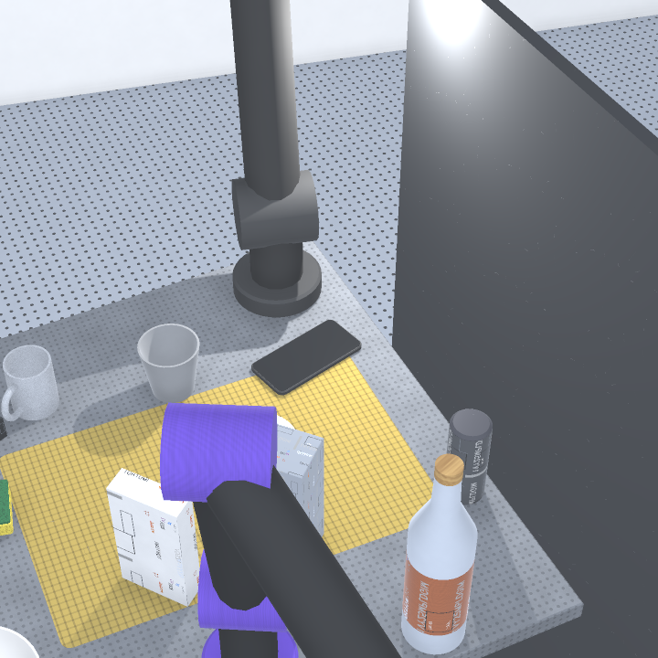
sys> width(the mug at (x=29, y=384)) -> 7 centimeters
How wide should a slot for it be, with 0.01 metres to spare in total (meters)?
0.08 metres
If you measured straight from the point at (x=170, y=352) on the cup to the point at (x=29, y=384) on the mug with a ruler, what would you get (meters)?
0.22 metres
